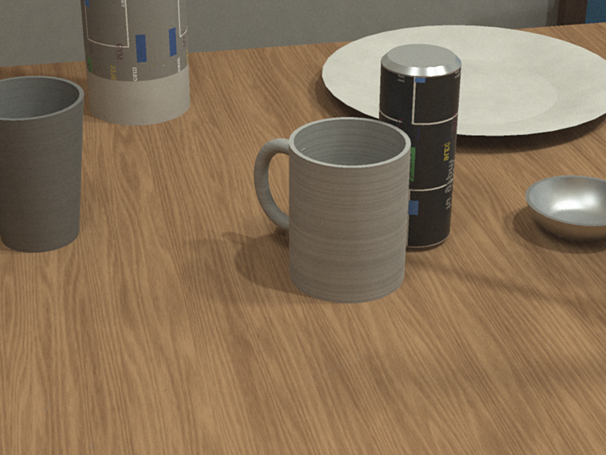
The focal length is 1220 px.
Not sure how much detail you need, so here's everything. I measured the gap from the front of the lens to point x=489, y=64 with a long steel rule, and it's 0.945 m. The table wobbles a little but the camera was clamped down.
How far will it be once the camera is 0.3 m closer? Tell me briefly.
It works out to 0.645 m.
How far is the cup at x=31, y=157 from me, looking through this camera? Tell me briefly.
That's 0.655 m.
